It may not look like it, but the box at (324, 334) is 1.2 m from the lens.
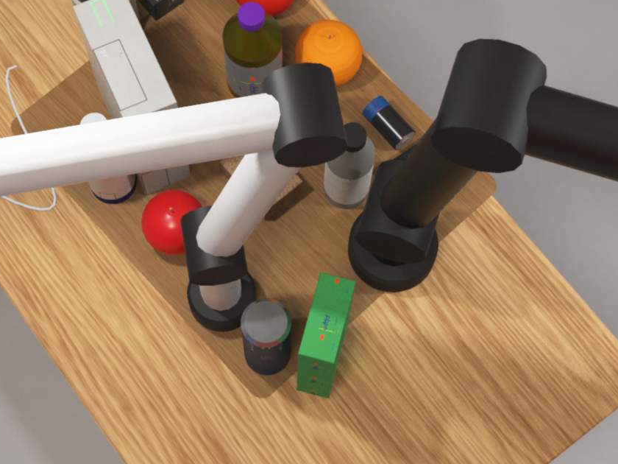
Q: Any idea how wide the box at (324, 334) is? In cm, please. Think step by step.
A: Distance = 120.0 cm (your figure)
Endpoints: (305, 330), (342, 340)
Size in the image = sqrt((342 - 305)**2 + (340 - 330)**2) = 38 px
Focal length ~ 1220 px
True size = distance * size in the image / focal length = 120.0 * 38 / 1220 = 3.7 cm
